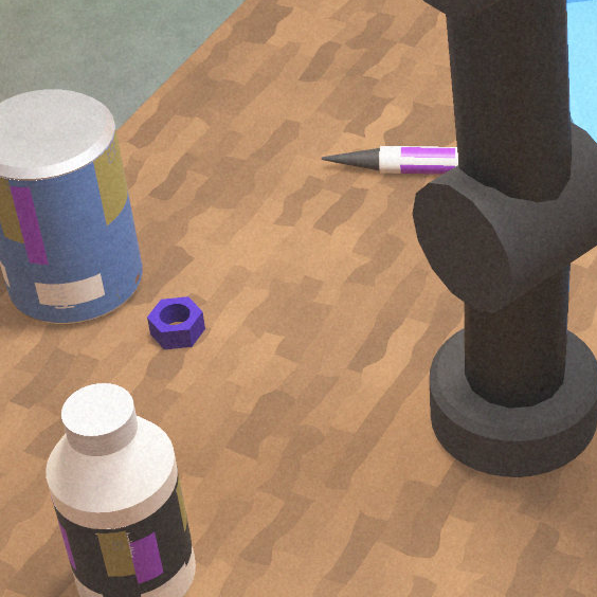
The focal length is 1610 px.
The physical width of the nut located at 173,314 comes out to 2.9 centimeters.
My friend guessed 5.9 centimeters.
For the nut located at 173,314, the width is 2.9 centimeters.
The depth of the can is 82.4 centimeters.
